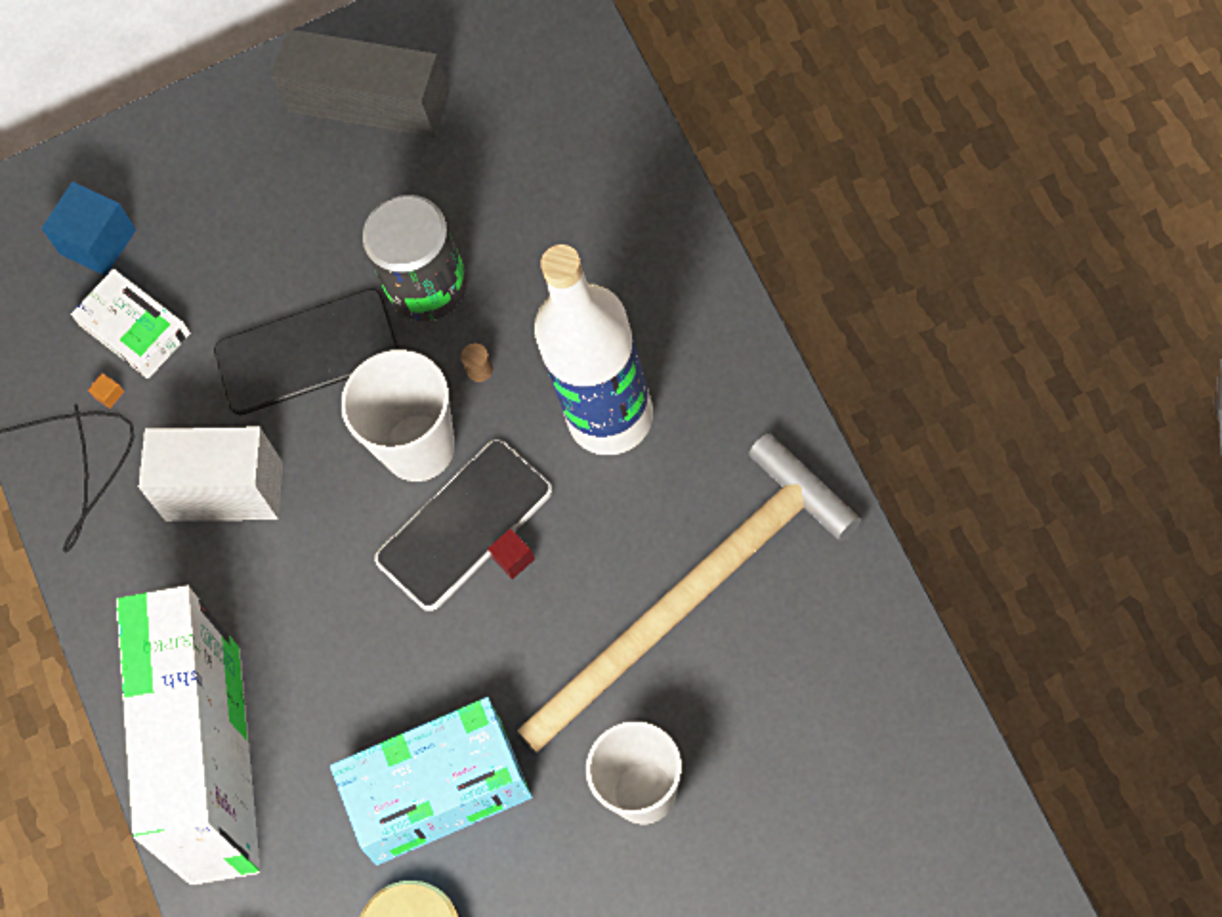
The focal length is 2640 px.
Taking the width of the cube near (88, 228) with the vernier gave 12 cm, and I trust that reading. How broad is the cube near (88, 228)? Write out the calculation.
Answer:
True size = 12.0 cm, as given
No estimate is needed, so the answer is 12.0 cm.
